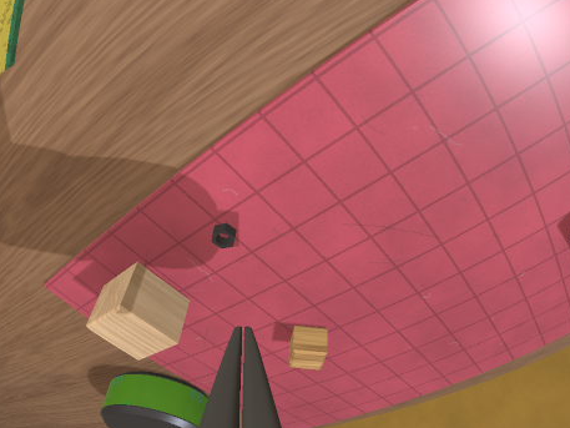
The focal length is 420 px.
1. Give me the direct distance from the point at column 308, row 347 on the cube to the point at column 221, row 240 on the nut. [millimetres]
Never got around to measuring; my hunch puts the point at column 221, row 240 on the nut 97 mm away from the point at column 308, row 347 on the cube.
75
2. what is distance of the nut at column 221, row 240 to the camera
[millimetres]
179
